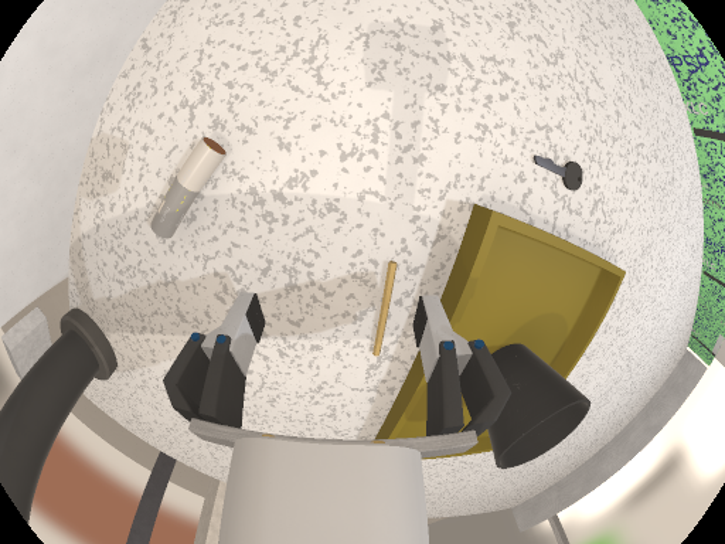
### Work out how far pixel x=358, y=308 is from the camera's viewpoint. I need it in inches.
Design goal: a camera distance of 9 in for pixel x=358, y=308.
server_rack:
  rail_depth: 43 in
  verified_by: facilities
7 in

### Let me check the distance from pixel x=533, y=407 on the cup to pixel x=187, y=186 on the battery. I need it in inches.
10 in

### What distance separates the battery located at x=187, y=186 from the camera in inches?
5 in

